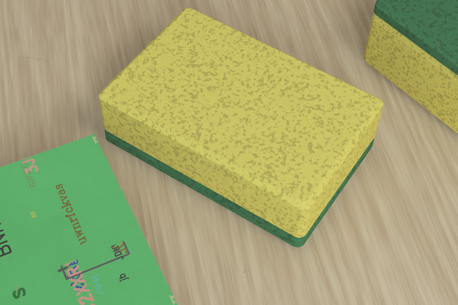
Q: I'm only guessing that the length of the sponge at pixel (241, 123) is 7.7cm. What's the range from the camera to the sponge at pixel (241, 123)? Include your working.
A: Physical size ≈ 9.6 cm
Endpoints: (134, 58), (348, 179)
Size in the image = √((348 − 134)² + (179 − 58)²) = 246 px
Focal length ≈ 810 px
Distance = focal length × physical size / size in the image = 810 × 9.6 / 246 = 31.6 cm
